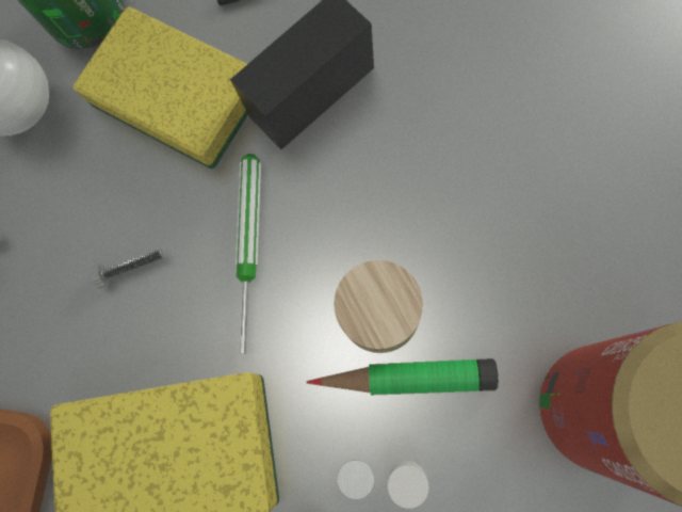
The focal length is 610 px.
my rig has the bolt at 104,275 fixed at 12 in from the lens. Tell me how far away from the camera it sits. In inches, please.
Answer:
Using the given value, 12 in.
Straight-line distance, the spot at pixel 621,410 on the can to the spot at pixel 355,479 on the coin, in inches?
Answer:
Straight line: 5.4 in.
